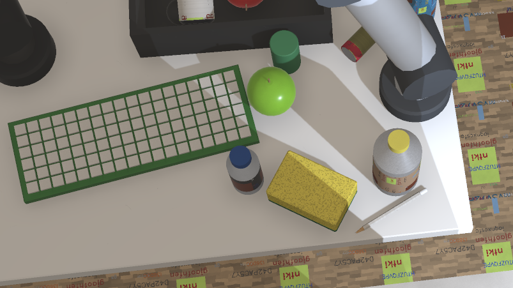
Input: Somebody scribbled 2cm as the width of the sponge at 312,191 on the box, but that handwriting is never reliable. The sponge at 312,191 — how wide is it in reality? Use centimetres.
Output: 8 centimeters.
